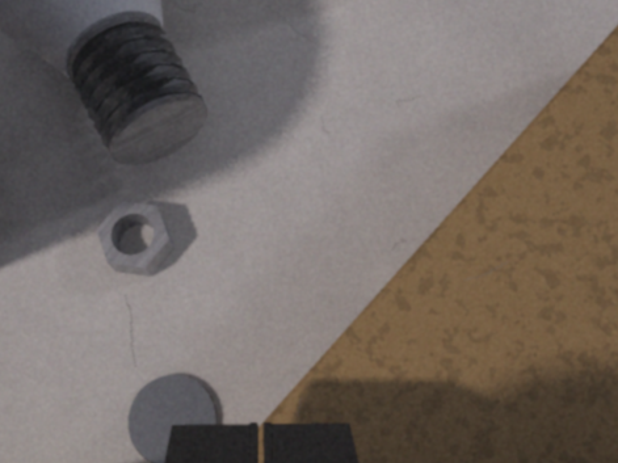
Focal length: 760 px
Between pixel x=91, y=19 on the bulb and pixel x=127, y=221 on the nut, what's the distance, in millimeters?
Around 50 mm.
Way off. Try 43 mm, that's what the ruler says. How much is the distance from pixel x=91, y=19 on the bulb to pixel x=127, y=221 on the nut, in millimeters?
43 mm.
